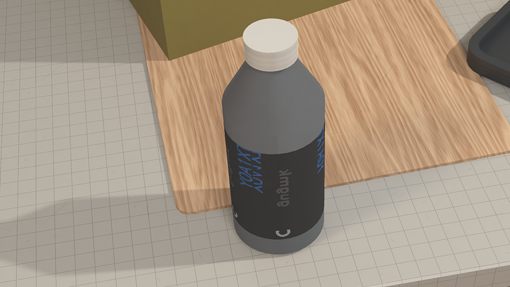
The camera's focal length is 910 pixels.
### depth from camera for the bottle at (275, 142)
507 millimeters

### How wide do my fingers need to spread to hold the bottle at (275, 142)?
58 millimeters

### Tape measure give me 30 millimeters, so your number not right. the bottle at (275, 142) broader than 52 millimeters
no

